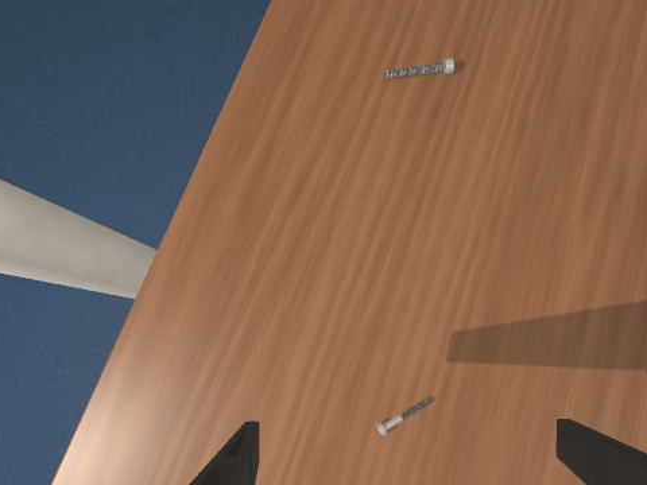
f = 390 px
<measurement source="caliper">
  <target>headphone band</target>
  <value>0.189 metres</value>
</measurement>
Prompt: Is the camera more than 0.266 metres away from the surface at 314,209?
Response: no

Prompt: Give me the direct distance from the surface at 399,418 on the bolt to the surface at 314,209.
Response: 0.109 metres

